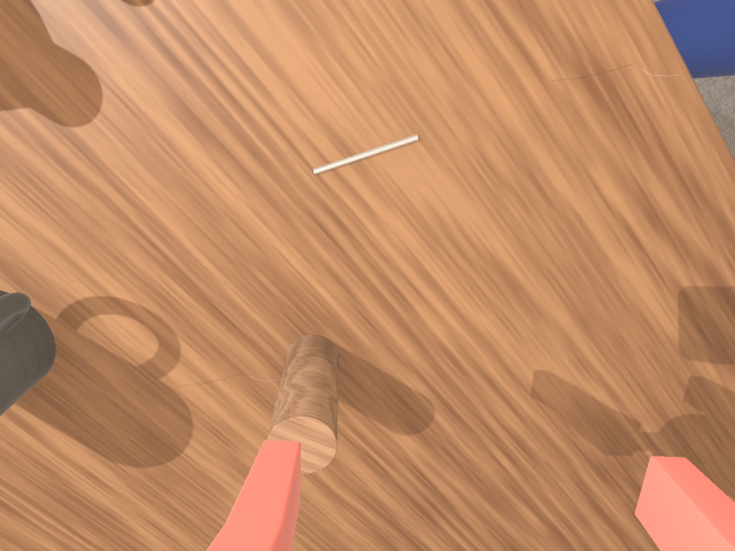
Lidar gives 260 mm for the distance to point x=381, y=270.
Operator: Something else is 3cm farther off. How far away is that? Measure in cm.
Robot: 29
